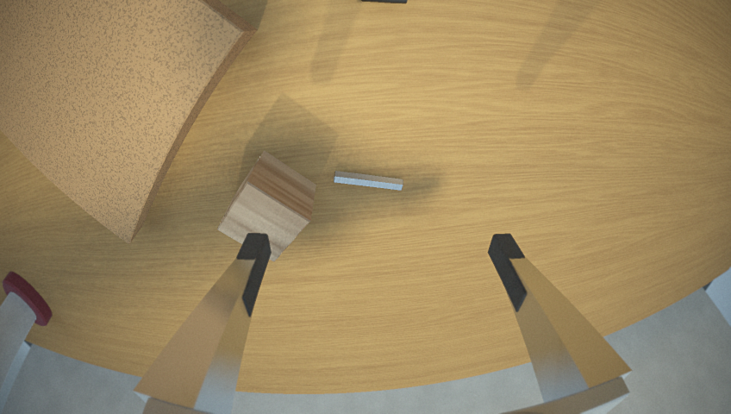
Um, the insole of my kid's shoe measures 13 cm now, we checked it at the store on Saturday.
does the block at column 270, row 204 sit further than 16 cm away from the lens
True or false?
false
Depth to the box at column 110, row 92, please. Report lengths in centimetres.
10
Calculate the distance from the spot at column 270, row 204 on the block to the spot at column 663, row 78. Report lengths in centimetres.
26
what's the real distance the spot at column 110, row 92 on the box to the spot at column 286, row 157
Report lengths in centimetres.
10
